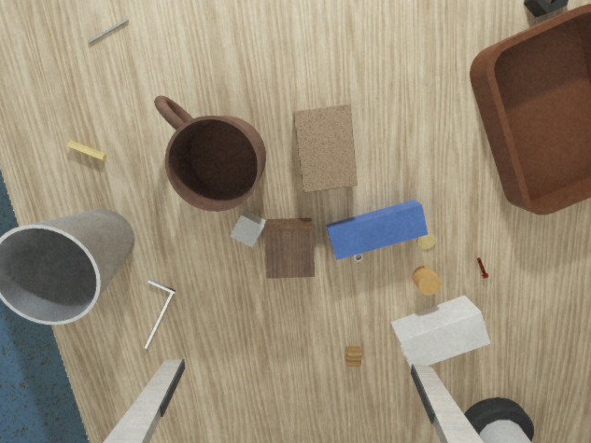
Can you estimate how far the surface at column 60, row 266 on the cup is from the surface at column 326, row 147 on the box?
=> Approx. 293 millimeters.
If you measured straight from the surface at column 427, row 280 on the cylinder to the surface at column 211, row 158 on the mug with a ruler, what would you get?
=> Approx. 268 millimeters.
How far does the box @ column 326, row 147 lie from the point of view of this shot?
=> Approx. 359 millimeters.
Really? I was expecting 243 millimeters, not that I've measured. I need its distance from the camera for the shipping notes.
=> Approx. 359 millimeters.
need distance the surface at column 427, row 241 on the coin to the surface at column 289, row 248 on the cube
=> Approx. 162 millimeters.
